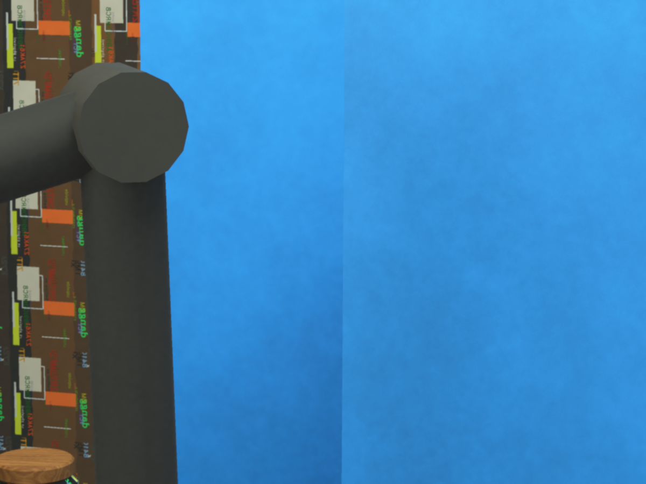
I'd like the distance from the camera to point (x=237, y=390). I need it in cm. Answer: 175.8 cm
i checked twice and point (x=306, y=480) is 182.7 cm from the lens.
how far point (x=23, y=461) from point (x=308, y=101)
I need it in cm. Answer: 41.5 cm
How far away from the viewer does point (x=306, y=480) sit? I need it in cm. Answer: 182.7 cm
